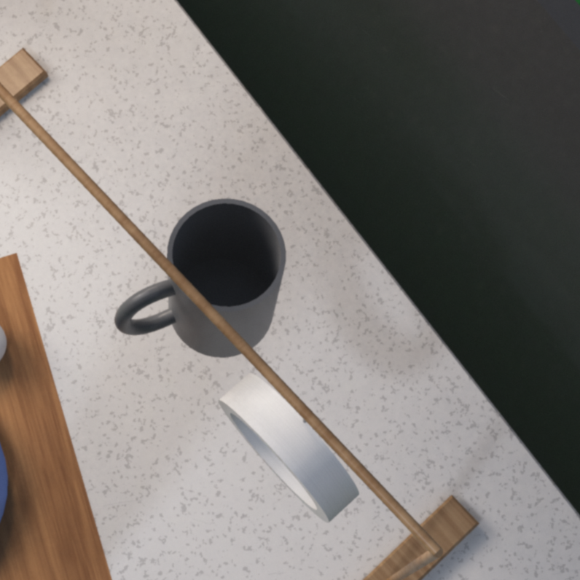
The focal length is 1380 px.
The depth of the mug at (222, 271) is 0.888 metres.
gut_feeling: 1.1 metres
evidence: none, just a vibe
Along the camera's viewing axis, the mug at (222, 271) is 0.888 metres out.
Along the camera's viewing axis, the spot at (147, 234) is 1.105 metres out.
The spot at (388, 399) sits 1.072 metres from the camera.
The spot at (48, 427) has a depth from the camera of 1.064 metres.
